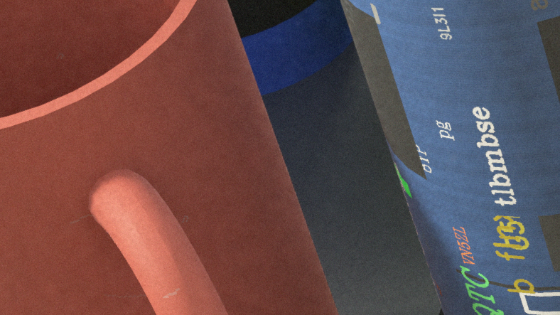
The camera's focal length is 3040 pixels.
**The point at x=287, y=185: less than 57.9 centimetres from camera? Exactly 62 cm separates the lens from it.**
No

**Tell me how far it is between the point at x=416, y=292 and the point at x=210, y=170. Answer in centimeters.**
11.5 centimetres

